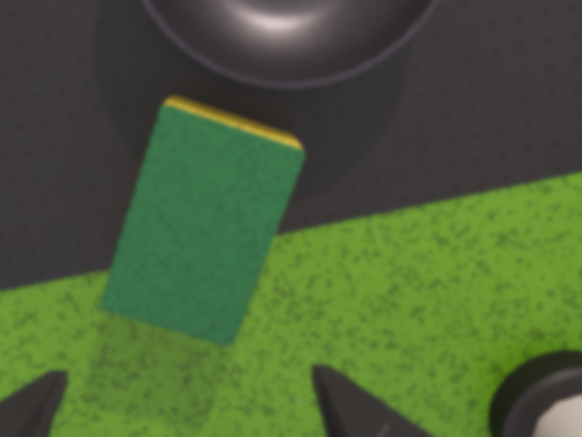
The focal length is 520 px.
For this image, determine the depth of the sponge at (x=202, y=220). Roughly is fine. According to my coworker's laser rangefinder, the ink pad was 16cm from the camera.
about 25cm
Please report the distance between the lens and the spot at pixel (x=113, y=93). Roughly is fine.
about 26cm
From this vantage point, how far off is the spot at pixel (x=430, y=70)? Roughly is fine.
about 29cm
